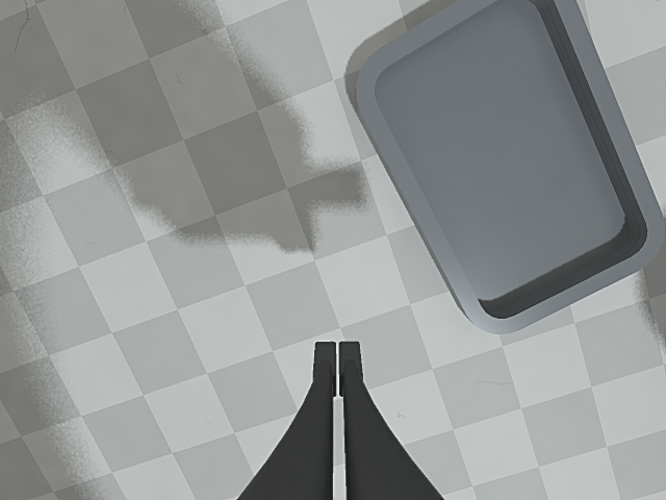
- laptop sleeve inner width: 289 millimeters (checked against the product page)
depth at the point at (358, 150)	158 millimeters.
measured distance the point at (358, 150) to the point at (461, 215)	57 millimeters.
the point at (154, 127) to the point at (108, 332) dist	106 millimeters.
